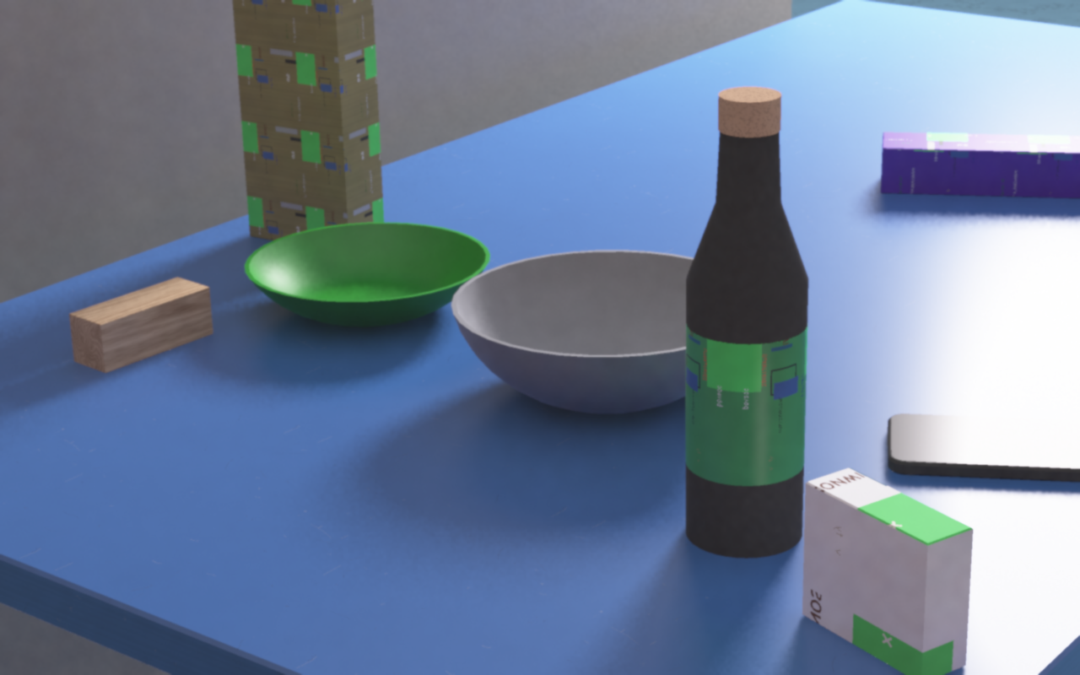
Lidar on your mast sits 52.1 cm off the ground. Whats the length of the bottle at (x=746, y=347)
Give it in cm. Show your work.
Depth ≈ 104.0 cm
Opposite edges: (745, 558), (748, 86)
Span in the image = √((748 − 745)² + (558 − 86)²) = 472 px
Focal length ≈ 2130 px
True span = depth × span in the image ÷ focal length = 104.0 × 472 ÷ 2130 = 23.0 cm
